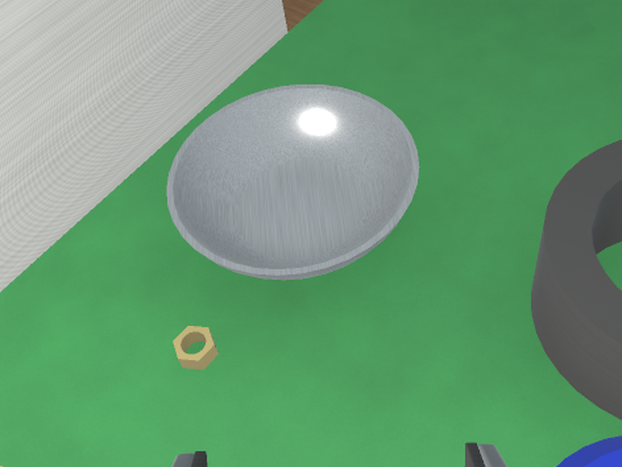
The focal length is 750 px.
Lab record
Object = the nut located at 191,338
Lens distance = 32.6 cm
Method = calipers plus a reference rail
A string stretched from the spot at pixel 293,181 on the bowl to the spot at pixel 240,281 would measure 6 cm.
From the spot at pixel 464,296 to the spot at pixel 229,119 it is 14.4 cm.
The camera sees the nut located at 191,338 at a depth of 32.6 cm.
